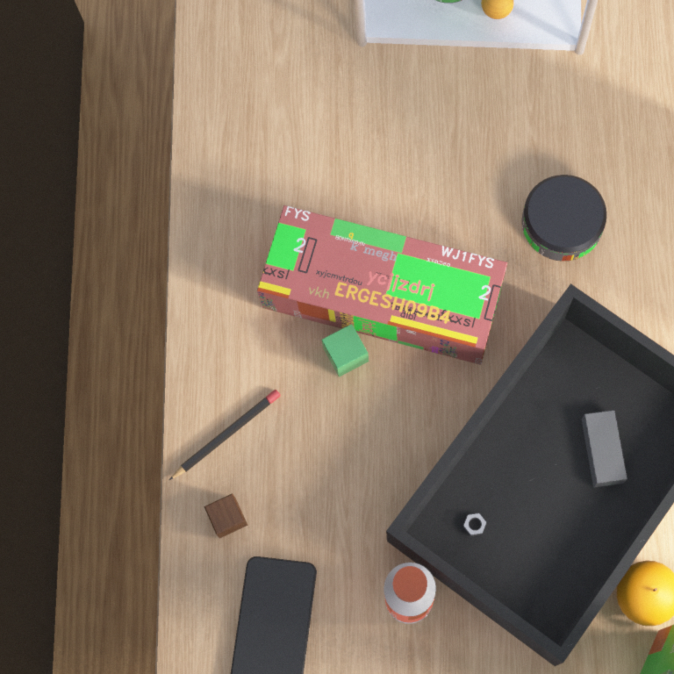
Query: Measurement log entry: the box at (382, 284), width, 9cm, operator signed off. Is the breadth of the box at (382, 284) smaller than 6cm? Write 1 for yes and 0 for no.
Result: 0
